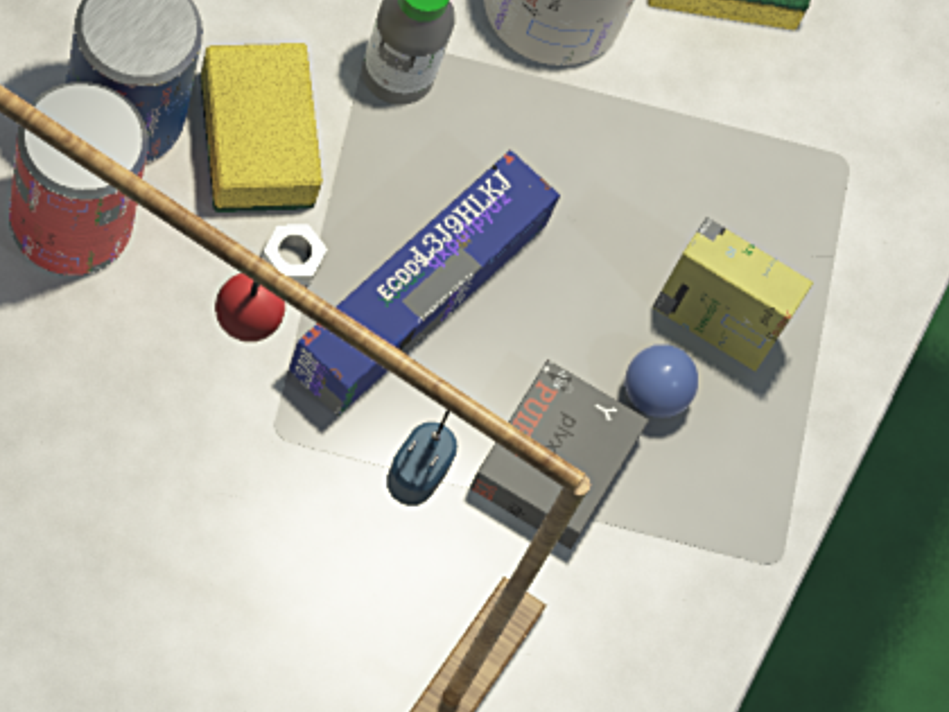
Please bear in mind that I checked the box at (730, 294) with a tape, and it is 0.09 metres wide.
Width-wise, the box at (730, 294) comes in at 0.09 metres.
